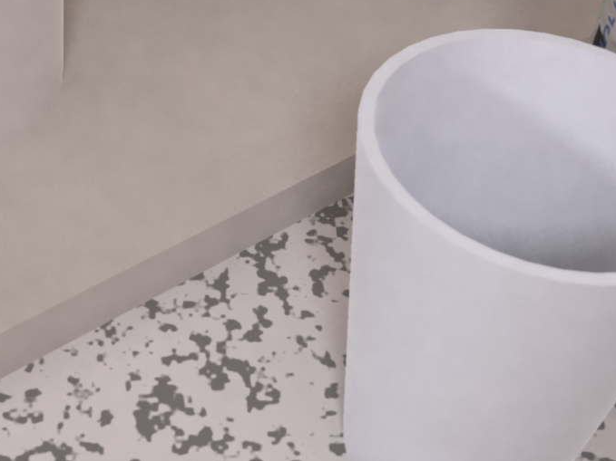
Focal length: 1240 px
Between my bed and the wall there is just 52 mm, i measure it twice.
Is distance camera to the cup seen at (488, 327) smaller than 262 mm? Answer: yes
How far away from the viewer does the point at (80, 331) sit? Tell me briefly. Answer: Approximately 312 mm.
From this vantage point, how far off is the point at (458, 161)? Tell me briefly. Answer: Depth: 282 mm.
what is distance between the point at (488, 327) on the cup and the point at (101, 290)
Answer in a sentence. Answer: They're about 117 mm apart.
